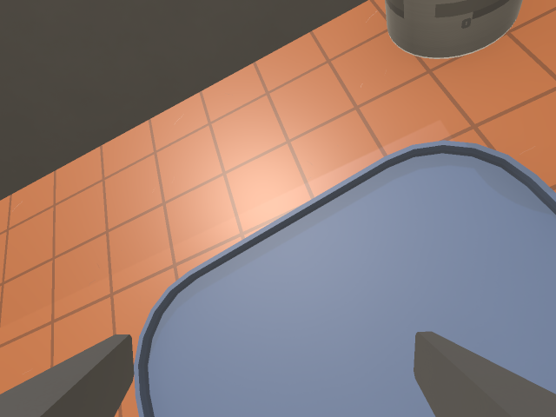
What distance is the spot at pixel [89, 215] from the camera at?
Approximately 10.2 inches
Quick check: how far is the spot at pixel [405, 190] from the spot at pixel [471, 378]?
Approximately 4.2 inches
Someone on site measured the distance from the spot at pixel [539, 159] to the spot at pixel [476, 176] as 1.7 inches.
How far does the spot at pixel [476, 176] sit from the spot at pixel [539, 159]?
1.7 inches
